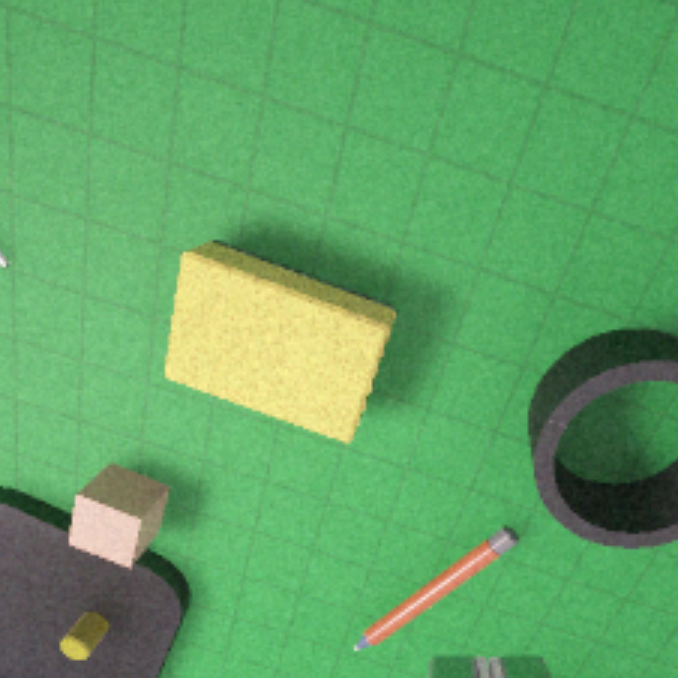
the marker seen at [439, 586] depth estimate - 34.6 cm
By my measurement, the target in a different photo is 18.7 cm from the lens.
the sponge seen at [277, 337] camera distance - 29.7 cm
